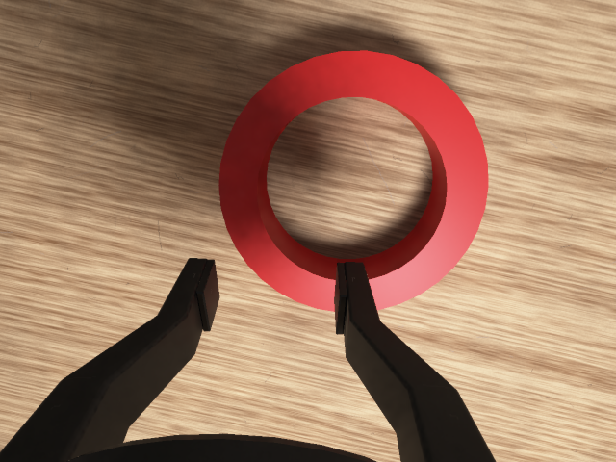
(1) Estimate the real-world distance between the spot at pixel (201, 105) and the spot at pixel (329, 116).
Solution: 0.057 m.
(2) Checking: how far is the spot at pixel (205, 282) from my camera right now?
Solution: 0.118 m.
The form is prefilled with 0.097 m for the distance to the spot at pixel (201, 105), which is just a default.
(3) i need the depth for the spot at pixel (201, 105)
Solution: 0.172 m.
